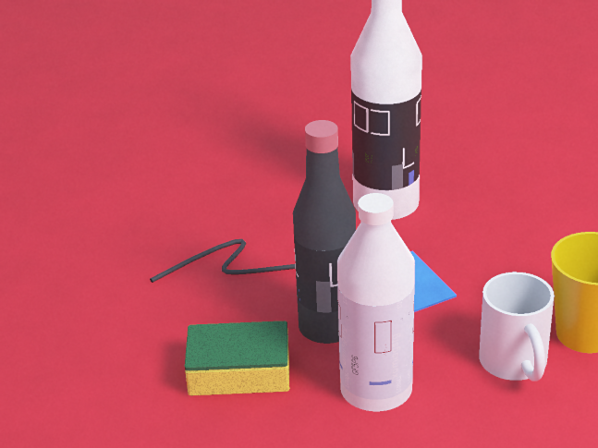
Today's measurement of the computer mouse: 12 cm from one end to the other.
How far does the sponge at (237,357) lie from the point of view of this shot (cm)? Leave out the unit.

120

